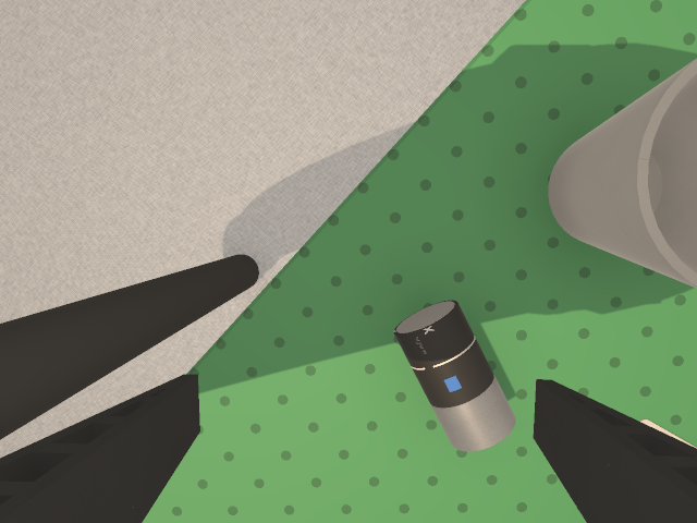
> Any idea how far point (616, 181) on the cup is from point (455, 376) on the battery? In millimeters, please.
99
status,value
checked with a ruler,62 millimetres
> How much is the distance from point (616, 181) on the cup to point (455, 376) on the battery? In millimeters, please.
62
